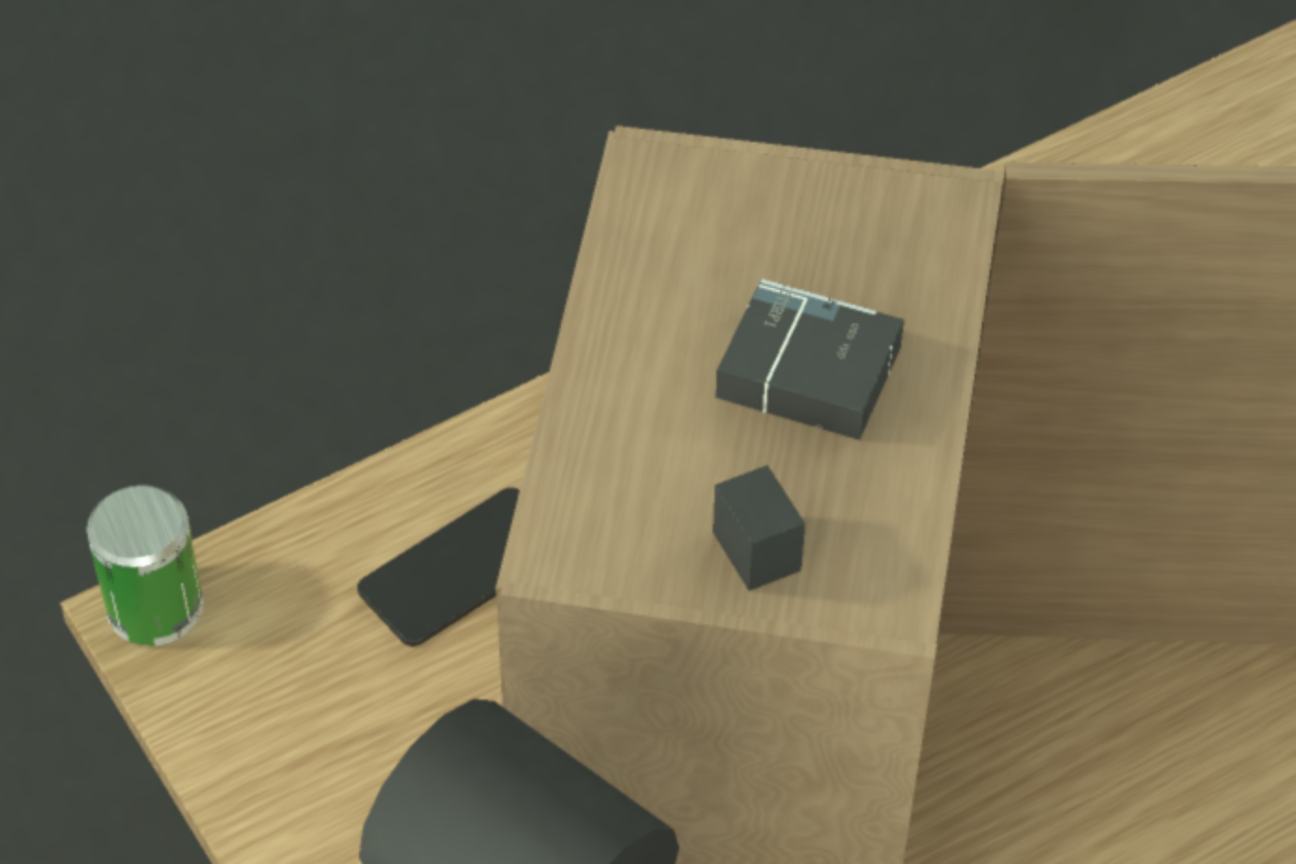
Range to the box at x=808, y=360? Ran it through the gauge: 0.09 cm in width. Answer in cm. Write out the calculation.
0.09 cm can't be right, so I'll go by the picture.
Real size ≈ 9.0 cm
Endpoints: (734, 336), (885, 380)
Size in pixels = √((885 − 734)² + (380 − 336)²) = 157 px
Focal length ≈ 2980 px
Distance = focal length × real size / size in pixels = 2980 × 9.0 / 157 = 170.8 cm
